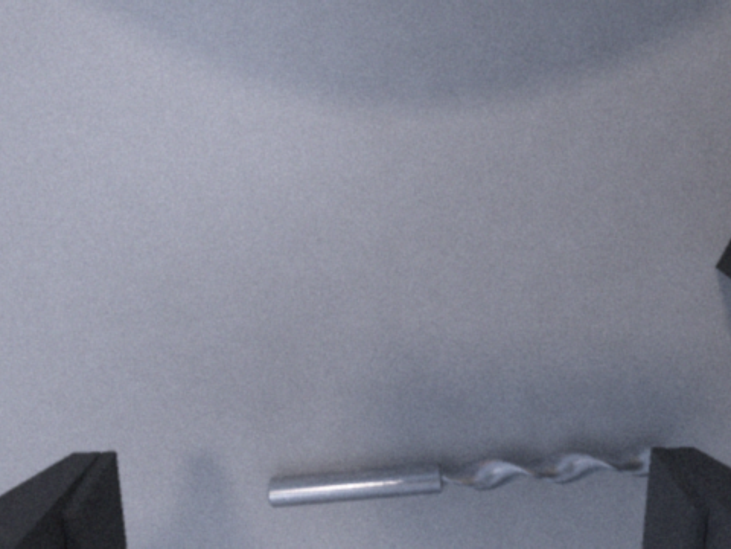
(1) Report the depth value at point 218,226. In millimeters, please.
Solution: 127 millimetres
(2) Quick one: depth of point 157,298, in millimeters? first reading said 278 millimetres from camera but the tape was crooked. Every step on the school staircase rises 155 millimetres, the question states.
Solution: 131 millimetres
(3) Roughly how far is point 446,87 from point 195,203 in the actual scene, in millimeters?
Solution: 43 millimetres
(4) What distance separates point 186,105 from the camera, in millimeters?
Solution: 121 millimetres
